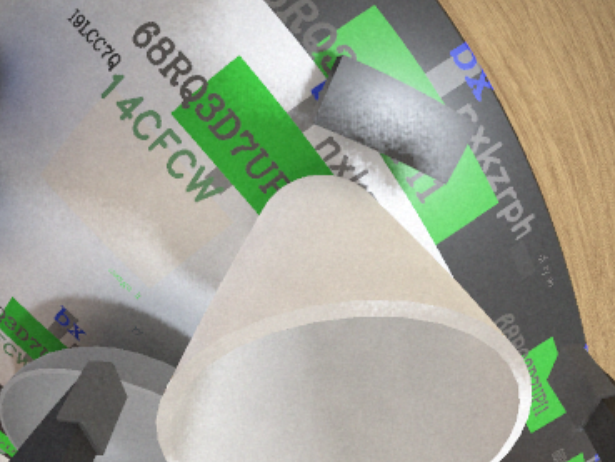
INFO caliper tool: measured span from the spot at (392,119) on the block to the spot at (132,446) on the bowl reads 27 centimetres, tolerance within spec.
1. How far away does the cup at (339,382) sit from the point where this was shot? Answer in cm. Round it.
13 centimetres
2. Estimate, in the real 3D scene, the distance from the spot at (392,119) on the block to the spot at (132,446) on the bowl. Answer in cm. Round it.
27 centimetres
